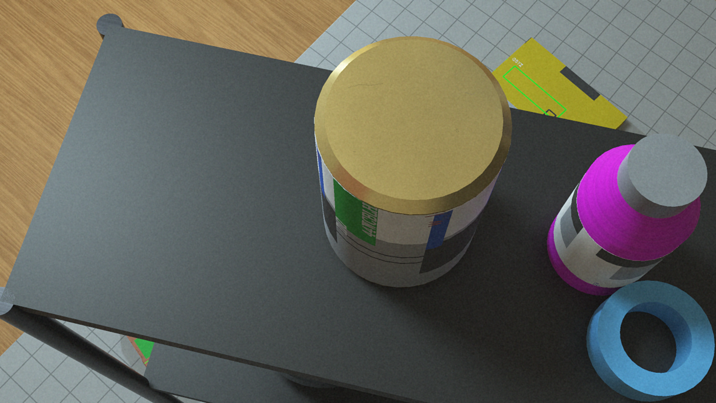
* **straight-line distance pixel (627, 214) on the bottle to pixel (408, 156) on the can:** 9.3 centimeters.
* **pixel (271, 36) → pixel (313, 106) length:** 141.1 centimeters.
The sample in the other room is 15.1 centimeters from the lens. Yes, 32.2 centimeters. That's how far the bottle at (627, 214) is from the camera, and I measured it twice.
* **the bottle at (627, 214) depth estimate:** 32.2 centimeters.
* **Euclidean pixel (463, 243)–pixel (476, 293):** 4.3 centimeters.
